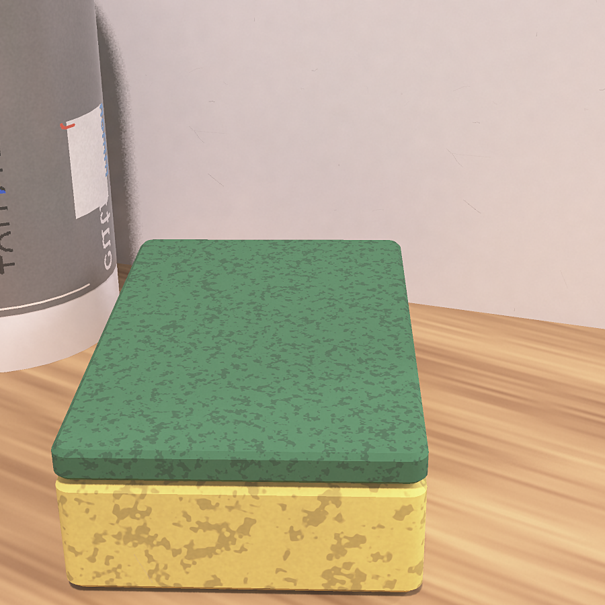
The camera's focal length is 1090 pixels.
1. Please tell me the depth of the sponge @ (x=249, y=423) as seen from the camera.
0.188 m.
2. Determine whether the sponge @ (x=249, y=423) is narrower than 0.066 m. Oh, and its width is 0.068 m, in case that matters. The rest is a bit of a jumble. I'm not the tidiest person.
No.
